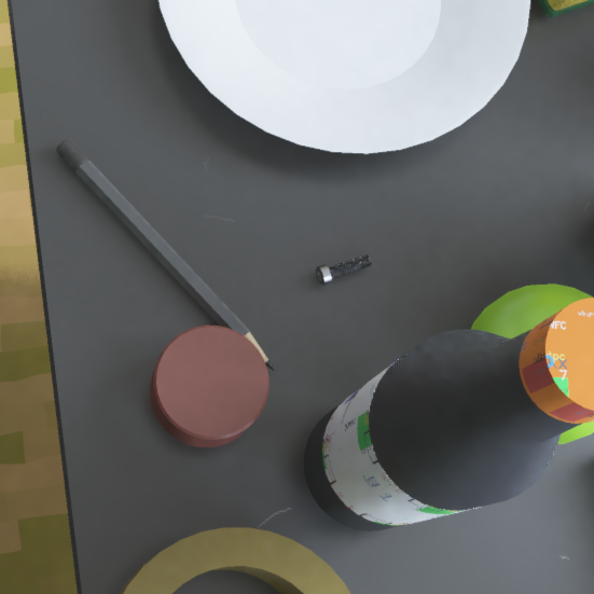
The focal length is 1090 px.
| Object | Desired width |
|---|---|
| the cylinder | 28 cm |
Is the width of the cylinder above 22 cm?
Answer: no
